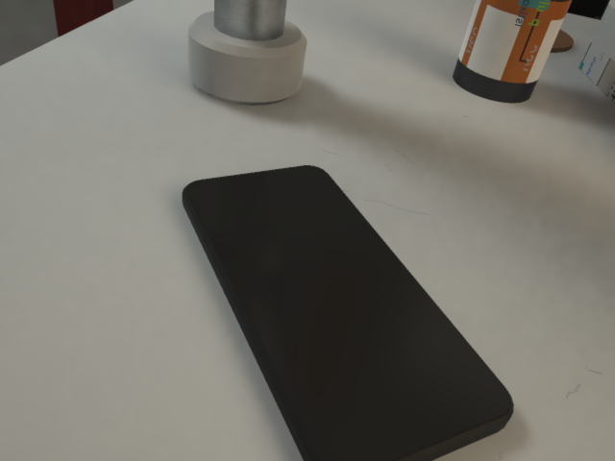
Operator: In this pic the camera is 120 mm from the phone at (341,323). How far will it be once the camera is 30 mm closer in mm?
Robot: 90 mm
